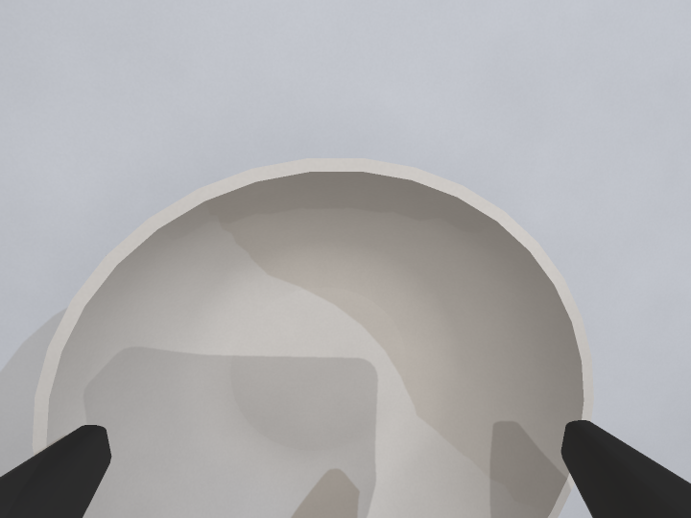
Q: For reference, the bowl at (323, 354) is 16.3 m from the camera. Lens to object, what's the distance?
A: I think there's been a mix-up: it looks like 16.3 centimetres, not 16.3 m.
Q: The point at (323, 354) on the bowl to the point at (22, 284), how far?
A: About 9.5 centimetres.
